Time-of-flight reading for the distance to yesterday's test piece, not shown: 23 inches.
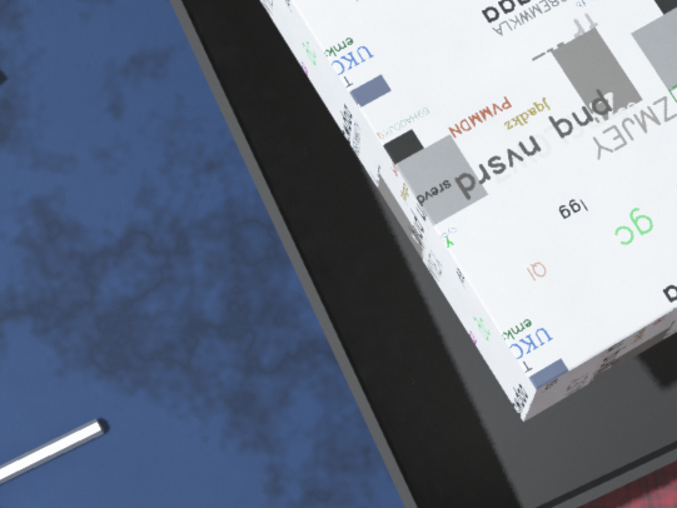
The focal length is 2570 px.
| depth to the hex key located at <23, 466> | 46 inches |
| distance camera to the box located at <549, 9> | 41 inches |
